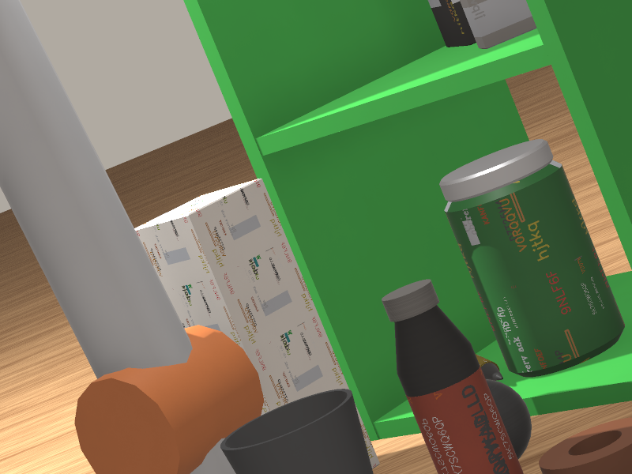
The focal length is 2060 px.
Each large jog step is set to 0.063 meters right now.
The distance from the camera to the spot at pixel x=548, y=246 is 1.359 meters.
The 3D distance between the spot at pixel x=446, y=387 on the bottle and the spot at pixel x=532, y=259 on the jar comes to 0.239 meters.
